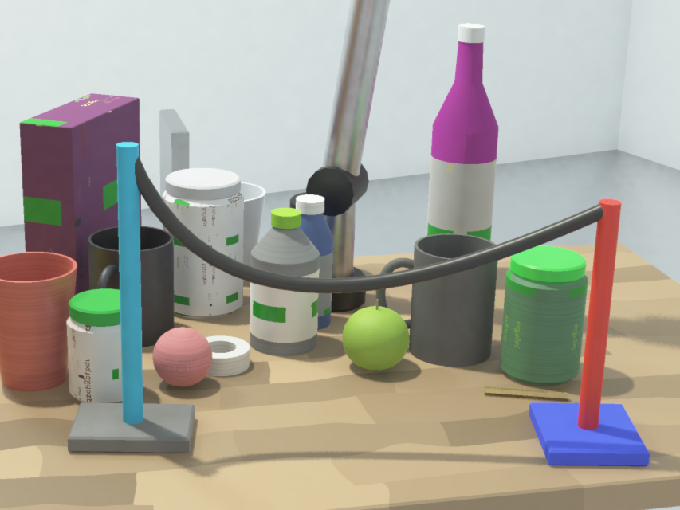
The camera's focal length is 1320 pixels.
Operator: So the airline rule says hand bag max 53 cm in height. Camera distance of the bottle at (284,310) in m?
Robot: 1.32 m.
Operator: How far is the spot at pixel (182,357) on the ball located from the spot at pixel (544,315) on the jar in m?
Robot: Approximately 0.34 m.
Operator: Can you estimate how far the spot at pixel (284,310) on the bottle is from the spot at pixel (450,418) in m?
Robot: approx 0.21 m
